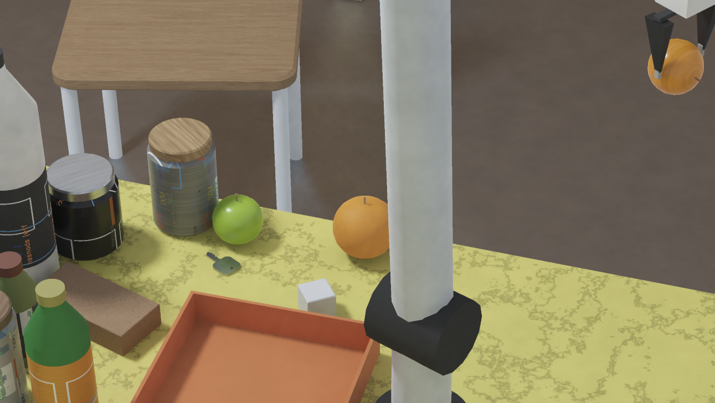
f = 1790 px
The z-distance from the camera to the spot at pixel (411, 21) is 1.5 metres.
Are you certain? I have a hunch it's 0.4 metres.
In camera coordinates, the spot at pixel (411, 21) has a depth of 1.5 metres.
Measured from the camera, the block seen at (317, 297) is 2 metres away.
